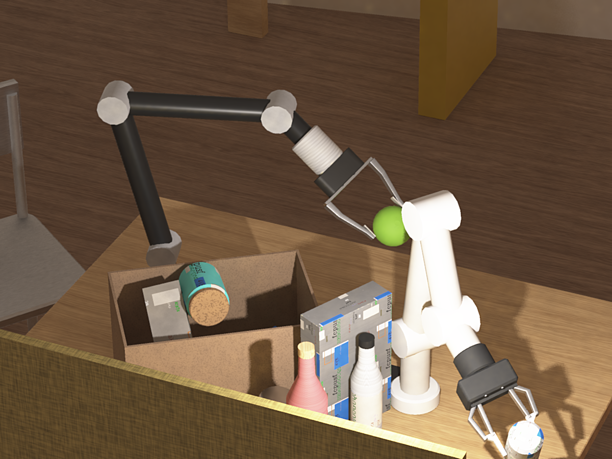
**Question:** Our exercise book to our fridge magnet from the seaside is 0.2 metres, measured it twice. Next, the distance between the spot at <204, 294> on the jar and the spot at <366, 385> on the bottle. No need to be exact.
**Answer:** 0.4 metres.

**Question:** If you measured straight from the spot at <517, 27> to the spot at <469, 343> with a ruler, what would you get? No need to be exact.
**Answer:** 3.7 metres.

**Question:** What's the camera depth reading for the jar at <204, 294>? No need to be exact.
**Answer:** 4.4 metres.

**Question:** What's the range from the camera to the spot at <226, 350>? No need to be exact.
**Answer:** 4.3 metres.

